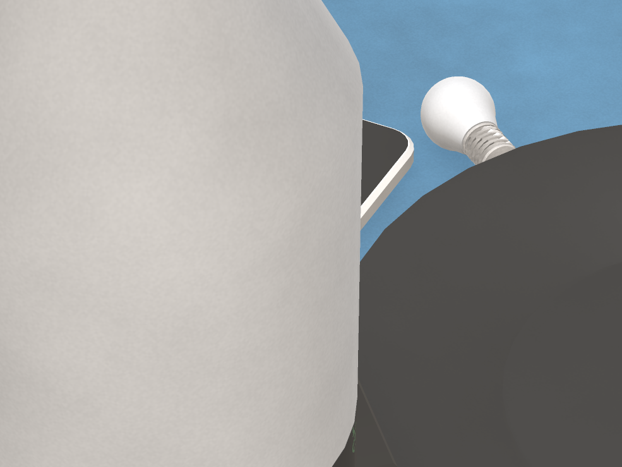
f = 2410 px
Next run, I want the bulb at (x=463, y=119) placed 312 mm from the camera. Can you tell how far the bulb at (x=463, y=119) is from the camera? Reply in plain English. Around 798 mm.
